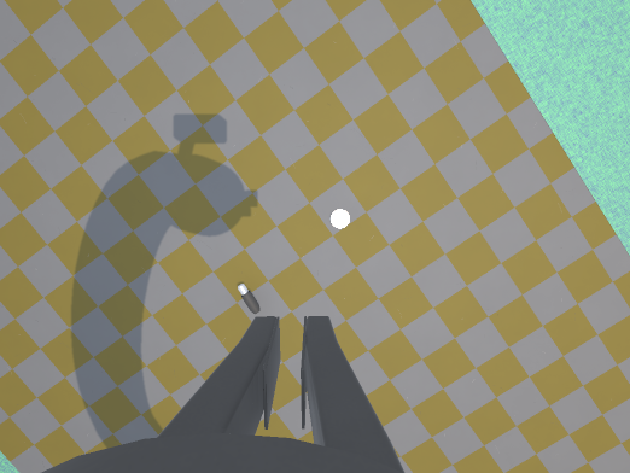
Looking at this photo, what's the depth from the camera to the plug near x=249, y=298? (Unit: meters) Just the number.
0.425
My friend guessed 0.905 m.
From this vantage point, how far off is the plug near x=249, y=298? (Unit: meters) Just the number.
0.425
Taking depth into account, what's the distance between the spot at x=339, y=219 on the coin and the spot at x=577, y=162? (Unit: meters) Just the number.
1.366
